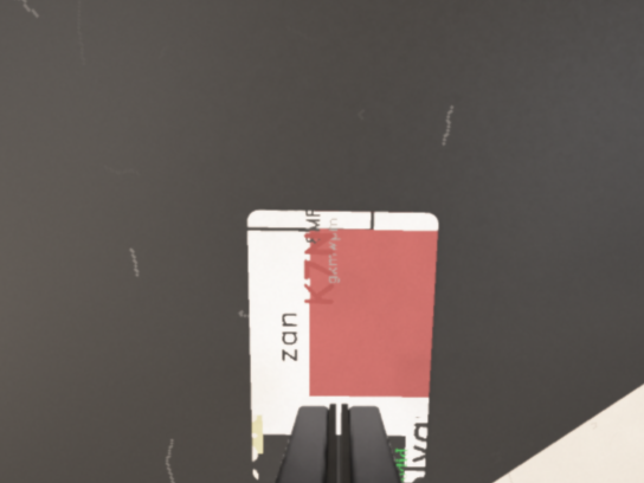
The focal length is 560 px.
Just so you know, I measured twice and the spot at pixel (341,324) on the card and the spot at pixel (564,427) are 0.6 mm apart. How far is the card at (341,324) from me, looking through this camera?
about 165 mm
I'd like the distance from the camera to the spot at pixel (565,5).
about 146 mm
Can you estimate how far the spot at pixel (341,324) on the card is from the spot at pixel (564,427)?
Roughly 78 mm. The 0.6 mm figure must have the wrong number or unit.
